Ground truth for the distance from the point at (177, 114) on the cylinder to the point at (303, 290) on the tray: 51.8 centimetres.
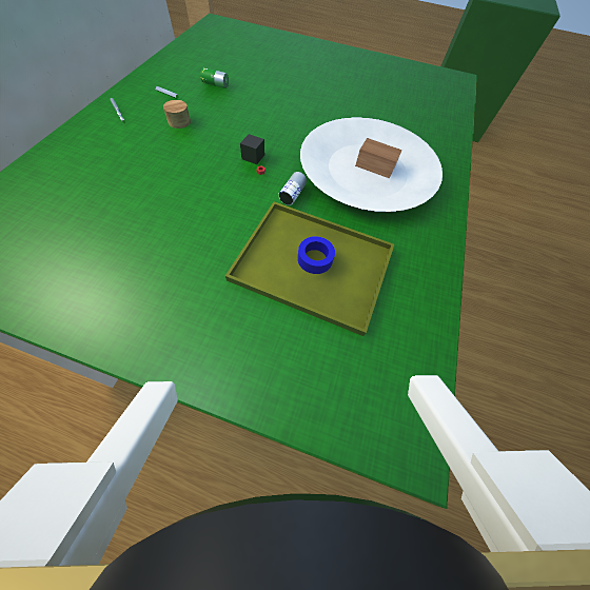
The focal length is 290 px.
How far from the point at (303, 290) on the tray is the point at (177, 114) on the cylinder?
51.8 centimetres

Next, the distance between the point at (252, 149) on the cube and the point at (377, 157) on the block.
26.4 centimetres

